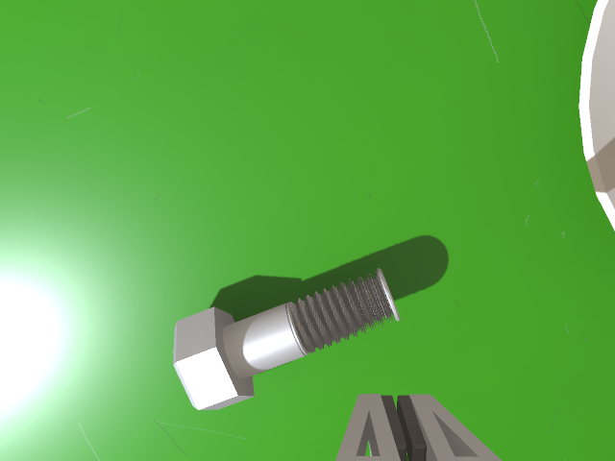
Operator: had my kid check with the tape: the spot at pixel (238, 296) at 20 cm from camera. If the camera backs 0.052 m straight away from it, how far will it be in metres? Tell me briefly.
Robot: That would be 0.252 m.
